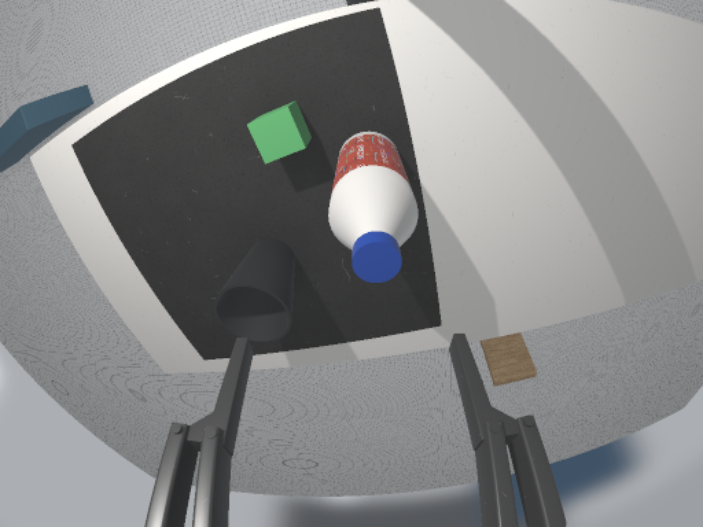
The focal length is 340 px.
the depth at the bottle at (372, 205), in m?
roughly 0.219 m
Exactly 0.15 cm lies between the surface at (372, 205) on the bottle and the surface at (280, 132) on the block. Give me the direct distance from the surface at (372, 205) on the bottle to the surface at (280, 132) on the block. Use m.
That 0.15 cm doesn't fit this picture. I'd estimate 0.149 m.
